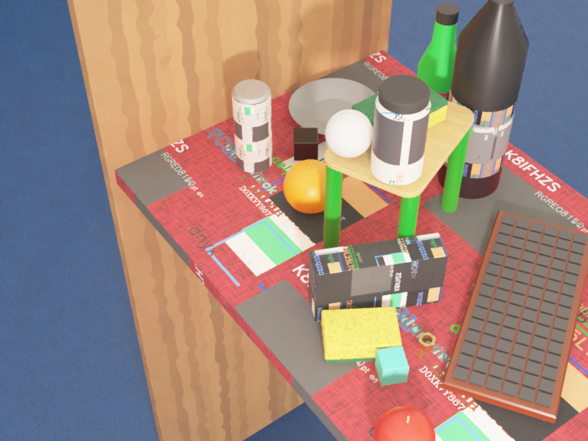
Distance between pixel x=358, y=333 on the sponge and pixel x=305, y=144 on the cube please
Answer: A string stretched from pixel x=358, y=333 on the sponge to pixel x=305, y=144 on the cube would measure 0.343 metres.
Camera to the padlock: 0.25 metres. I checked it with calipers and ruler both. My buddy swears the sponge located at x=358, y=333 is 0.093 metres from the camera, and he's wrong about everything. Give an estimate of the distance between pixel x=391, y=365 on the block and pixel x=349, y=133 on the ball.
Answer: As the crow flies, pixel x=391, y=365 on the block to pixel x=349, y=133 on the ball is 0.271 metres.
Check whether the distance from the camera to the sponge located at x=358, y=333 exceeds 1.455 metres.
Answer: no
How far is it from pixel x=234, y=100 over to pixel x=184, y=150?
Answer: In the real scene, pixel x=234, y=100 and pixel x=184, y=150 are separated by 0.158 metres, point to point.
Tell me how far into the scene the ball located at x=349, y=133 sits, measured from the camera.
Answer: The range from the camera to the ball located at x=349, y=133 is 1.035 metres.
